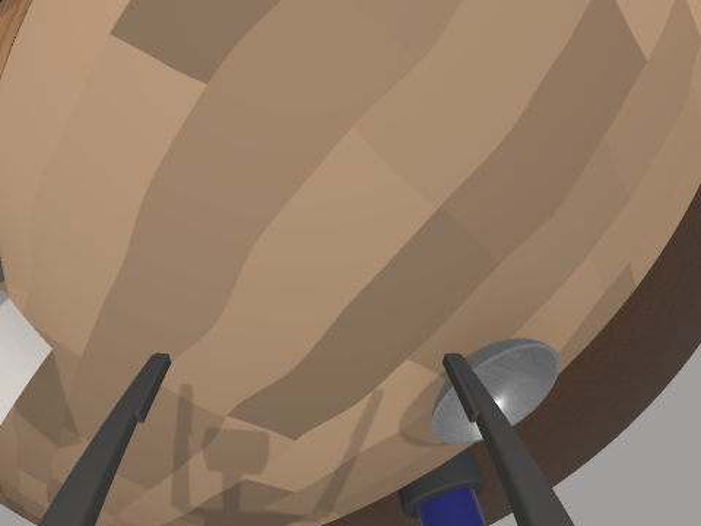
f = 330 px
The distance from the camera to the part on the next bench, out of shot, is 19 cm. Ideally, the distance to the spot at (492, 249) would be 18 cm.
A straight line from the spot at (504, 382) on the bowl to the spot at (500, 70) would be 19.3 cm long.
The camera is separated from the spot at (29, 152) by 9.8 cm.
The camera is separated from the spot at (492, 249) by 16.2 cm.
